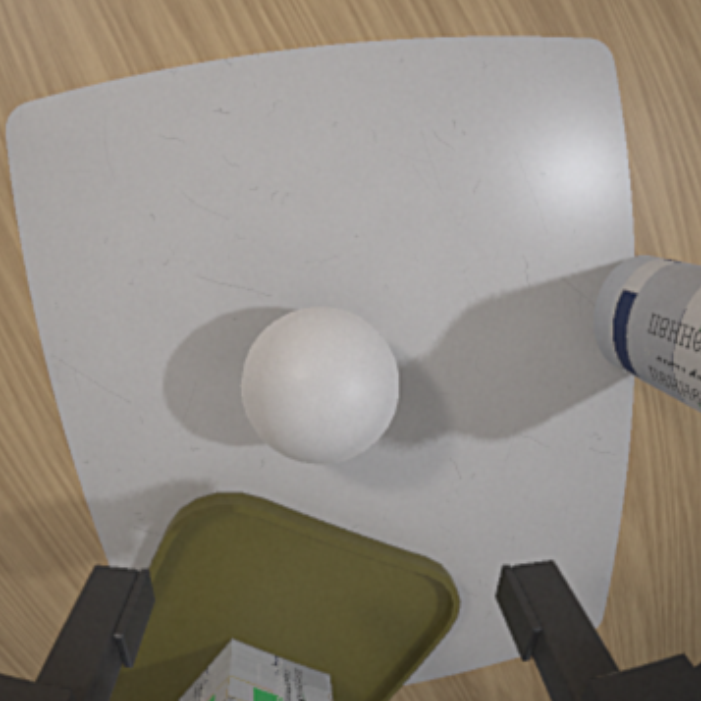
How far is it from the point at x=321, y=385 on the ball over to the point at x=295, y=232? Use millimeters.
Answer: Looks like 71 mm.
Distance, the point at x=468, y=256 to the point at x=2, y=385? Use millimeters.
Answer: Looks like 211 mm.
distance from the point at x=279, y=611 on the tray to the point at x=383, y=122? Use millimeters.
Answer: I'd say 232 mm.
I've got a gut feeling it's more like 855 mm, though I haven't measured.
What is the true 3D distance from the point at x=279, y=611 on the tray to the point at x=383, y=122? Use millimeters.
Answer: Close to 232 mm.
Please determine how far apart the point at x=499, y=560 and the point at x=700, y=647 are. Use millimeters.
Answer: approx 248 mm
